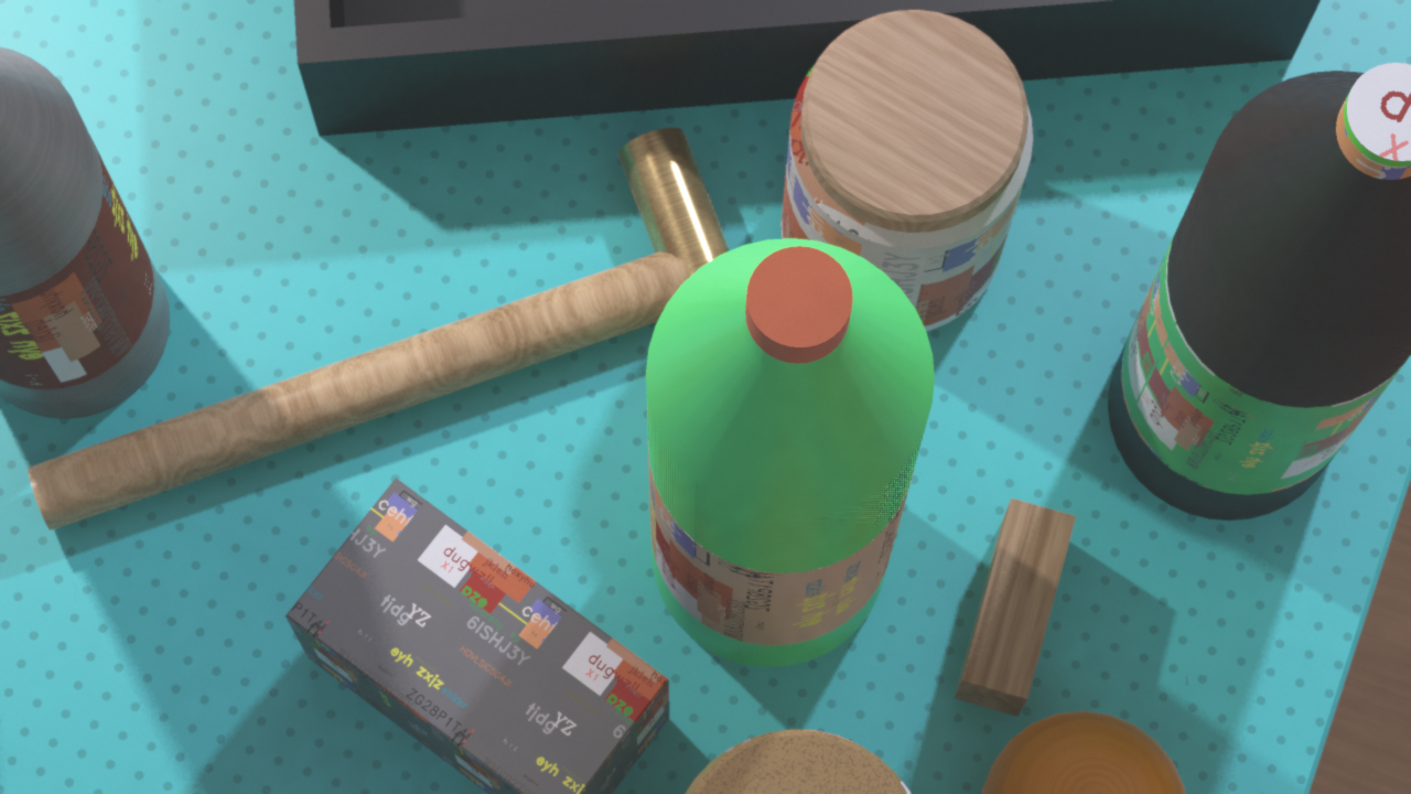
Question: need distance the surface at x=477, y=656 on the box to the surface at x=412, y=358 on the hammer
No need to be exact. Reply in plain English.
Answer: Taking depth into account, the surface at x=477, y=656 on the box and the surface at x=412, y=358 on the hammer are 14cm apart.

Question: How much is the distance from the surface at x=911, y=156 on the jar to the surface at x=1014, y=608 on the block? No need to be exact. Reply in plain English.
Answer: The direct distance between the surface at x=911, y=156 on the jar and the surface at x=1014, y=608 on the block works out to 17cm.

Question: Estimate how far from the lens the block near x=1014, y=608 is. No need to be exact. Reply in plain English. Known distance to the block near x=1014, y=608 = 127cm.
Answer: The distance between the lens and the block near x=1014, y=608 is 127cm.

